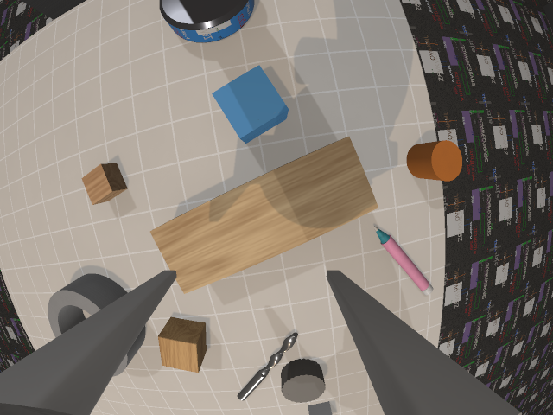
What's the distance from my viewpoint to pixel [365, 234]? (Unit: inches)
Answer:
9.4
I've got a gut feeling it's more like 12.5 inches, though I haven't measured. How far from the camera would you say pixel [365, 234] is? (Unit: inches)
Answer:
9.4
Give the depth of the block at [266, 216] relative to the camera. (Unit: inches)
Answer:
7.2
